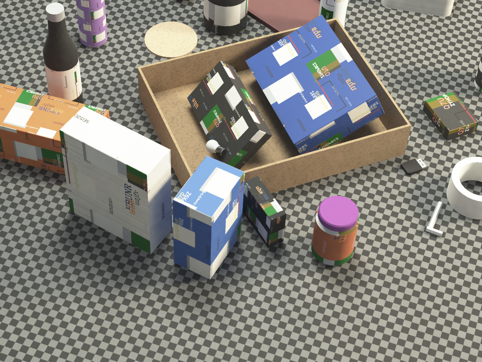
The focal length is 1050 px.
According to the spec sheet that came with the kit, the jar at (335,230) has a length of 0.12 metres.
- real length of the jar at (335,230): 0.12 metres
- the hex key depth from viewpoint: 1.82 metres
